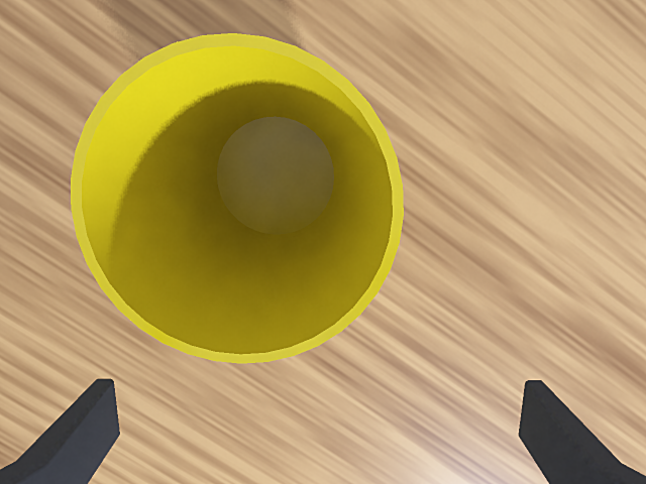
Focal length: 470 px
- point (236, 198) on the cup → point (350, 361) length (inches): 4
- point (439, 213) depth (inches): 9
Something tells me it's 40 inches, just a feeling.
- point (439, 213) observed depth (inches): 9
